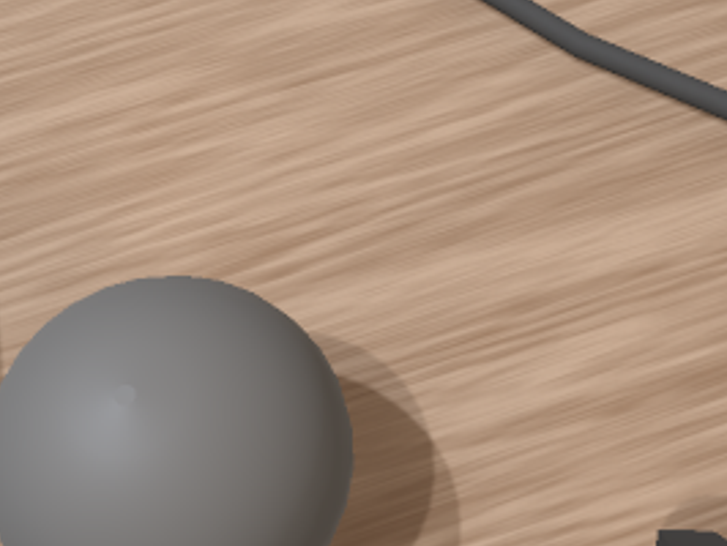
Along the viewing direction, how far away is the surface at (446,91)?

The surface at (446,91) sits about 156 millimeters away.

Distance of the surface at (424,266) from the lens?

The depth is 143 millimeters.

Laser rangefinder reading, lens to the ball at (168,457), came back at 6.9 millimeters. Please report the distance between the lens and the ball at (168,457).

Roughly 93 millimeters. The 6.9 millimeters figure must have the wrong number or unit.

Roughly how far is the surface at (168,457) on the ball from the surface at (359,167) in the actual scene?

Close to 69 millimeters.

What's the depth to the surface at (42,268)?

146 millimeters, roughly.

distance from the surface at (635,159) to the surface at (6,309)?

It comes to 93 millimeters.

